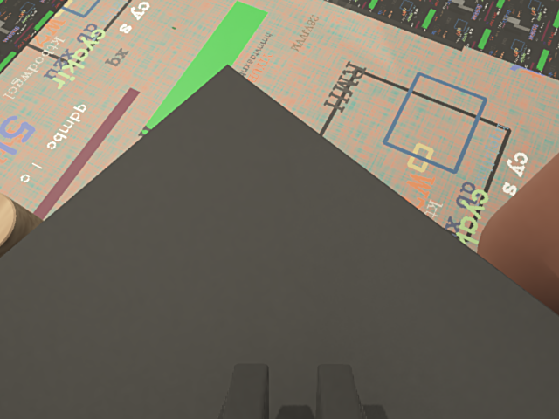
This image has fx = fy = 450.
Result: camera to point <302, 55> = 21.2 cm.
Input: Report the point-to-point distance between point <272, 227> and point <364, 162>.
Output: 8.4 cm
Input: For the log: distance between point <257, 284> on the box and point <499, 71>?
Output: 16.1 cm
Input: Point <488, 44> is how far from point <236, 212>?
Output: 107.2 cm
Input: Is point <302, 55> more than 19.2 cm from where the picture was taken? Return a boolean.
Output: True
